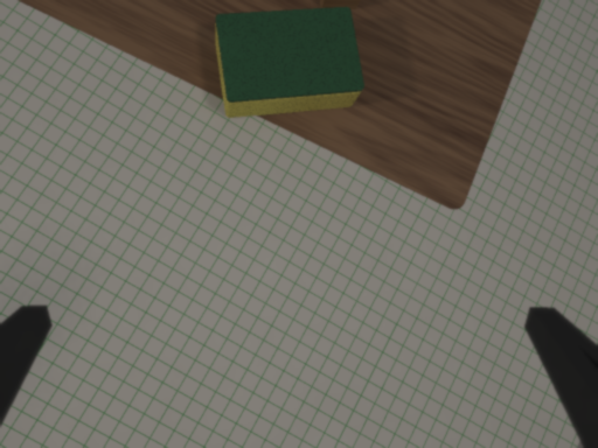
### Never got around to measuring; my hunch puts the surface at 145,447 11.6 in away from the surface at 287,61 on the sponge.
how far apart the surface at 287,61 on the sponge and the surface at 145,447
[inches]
approx. 11.9 in

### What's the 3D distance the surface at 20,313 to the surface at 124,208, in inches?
approx. 13 in

